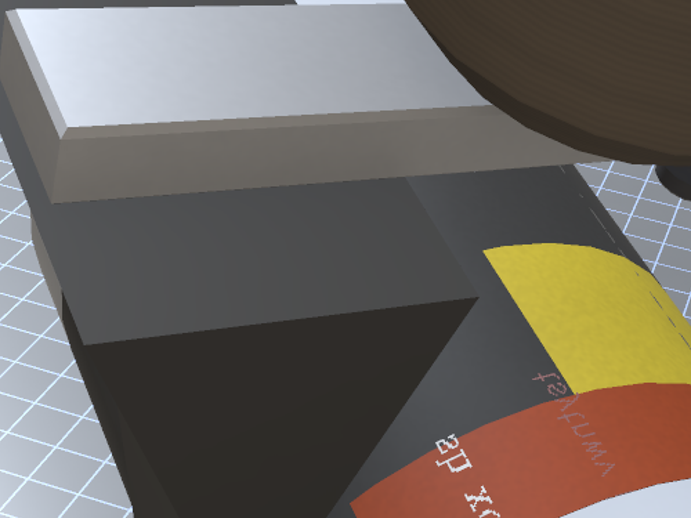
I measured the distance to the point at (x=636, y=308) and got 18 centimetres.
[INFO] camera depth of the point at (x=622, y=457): 15.9 centimetres
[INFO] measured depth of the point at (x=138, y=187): 11 centimetres
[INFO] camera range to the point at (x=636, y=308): 18 centimetres
